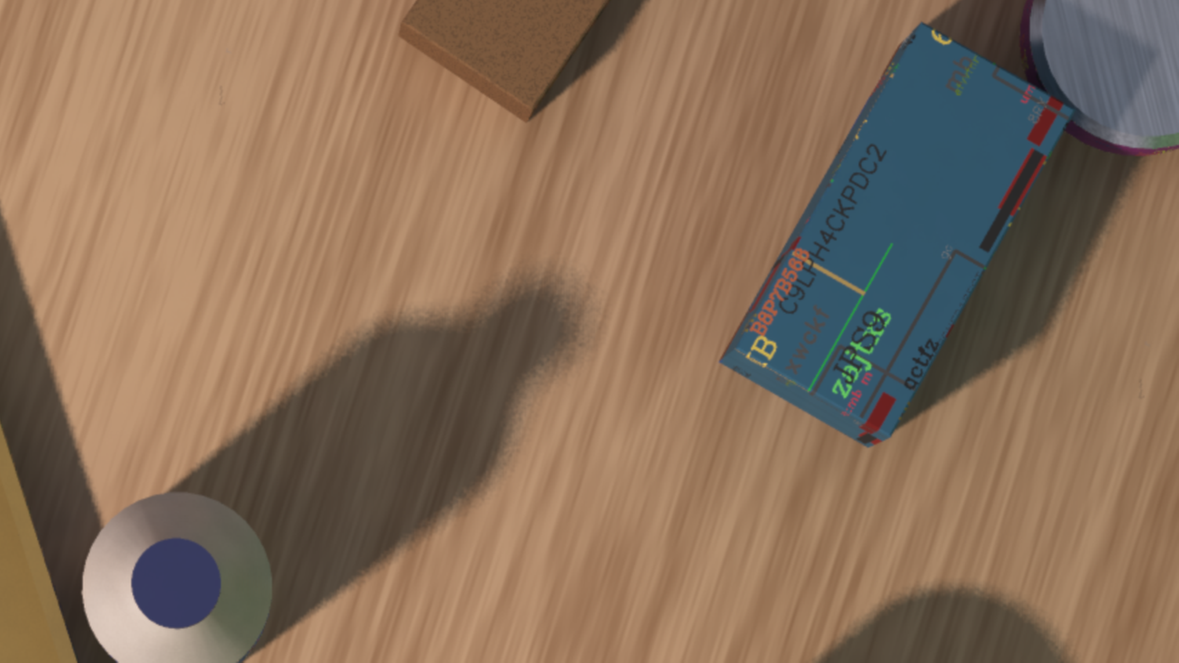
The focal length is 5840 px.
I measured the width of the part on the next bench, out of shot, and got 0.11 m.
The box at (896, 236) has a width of 0.07 m.
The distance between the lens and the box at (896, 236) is 2.06 m.
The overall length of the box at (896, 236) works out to 0.14 m.
